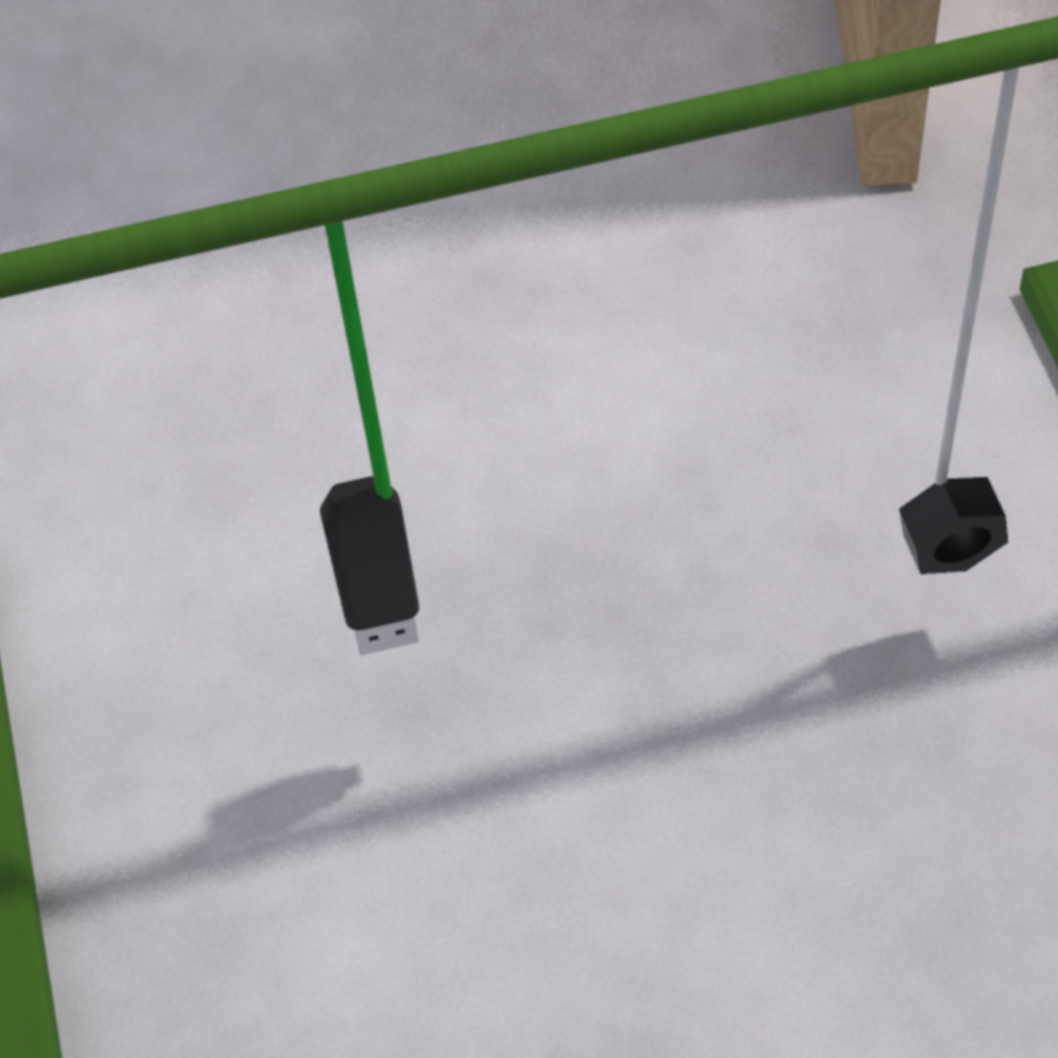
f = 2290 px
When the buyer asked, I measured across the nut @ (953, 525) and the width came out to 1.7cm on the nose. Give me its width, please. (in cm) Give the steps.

Real size = 1.7 cm, as given
No estimate is needed, so the answer is 1.7 cm.
